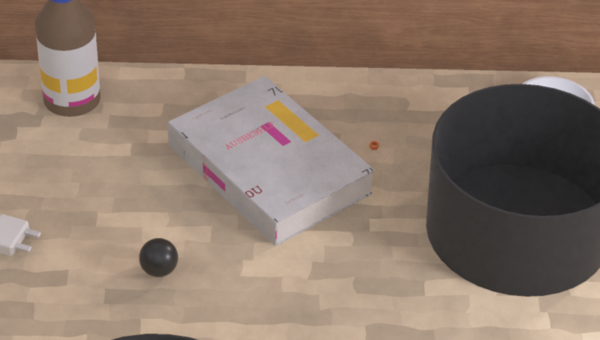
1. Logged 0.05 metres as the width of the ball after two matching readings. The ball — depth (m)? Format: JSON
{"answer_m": 2.07}
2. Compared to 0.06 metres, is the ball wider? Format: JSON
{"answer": false}
